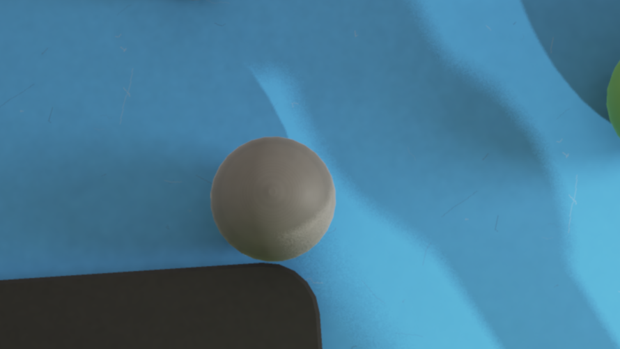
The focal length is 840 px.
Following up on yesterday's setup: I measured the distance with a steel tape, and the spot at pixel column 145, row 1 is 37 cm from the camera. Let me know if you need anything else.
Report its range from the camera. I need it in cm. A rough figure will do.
37 cm
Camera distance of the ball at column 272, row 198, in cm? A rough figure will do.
31 cm
